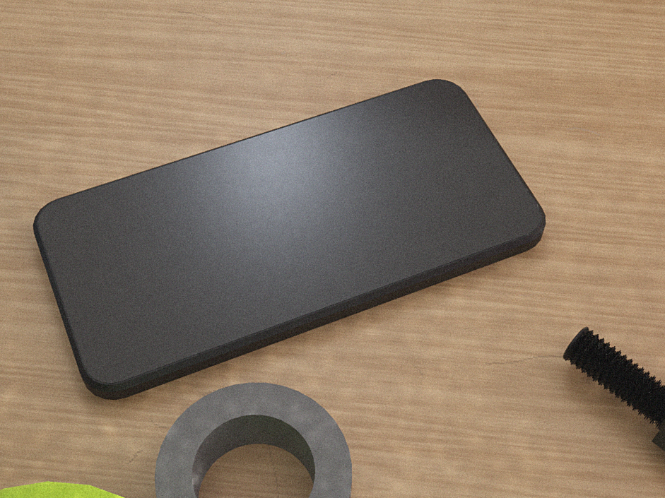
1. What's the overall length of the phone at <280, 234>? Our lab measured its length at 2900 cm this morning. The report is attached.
Roughly 15 cm. The 2900 cm figure must have the wrong number or unit.
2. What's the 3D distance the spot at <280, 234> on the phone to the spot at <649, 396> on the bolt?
11.8 cm
